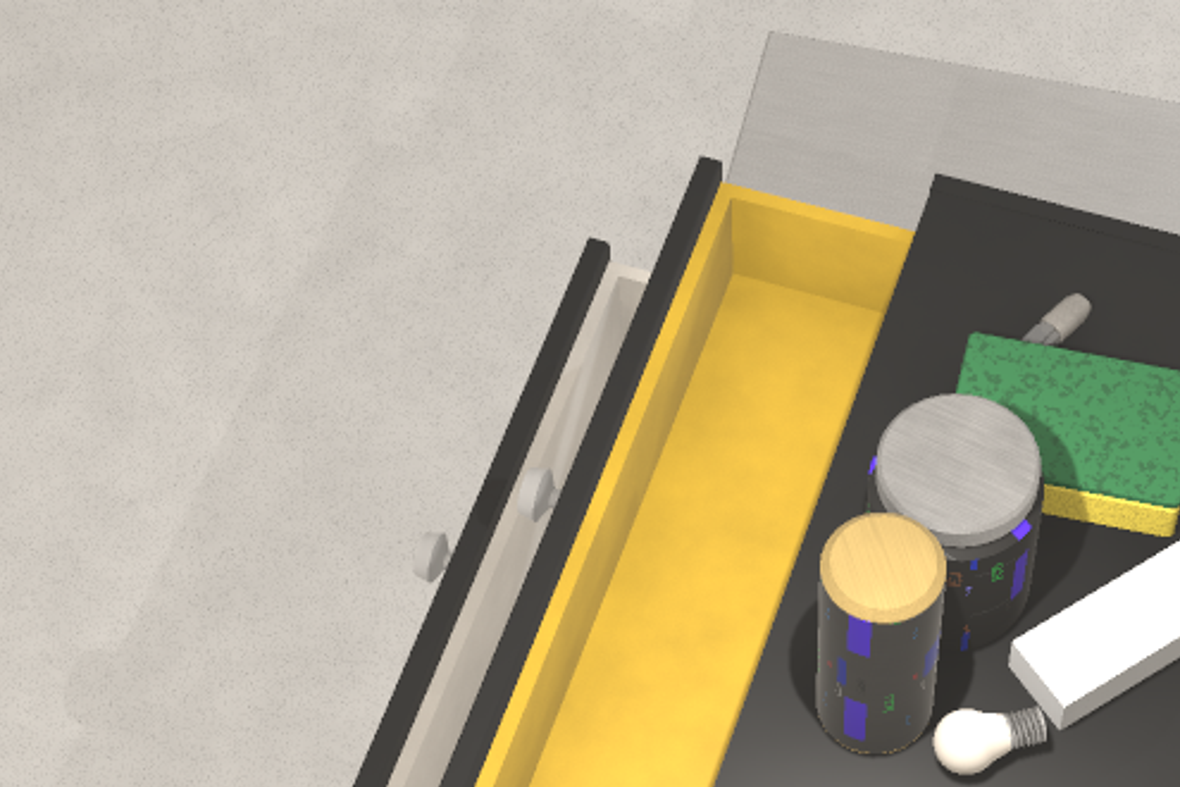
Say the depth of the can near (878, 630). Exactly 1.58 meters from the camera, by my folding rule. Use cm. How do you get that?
Depth = 158.0 cm (as stated)
There's nothing to calculate: the depth is 158.0 cm.
